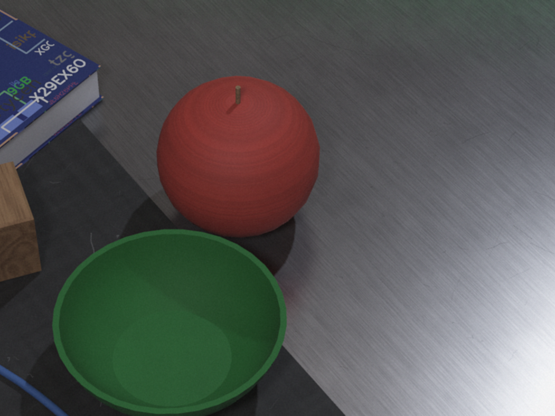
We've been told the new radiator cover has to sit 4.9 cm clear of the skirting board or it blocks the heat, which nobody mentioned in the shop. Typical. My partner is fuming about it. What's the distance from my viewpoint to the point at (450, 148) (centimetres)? 88.1 cm
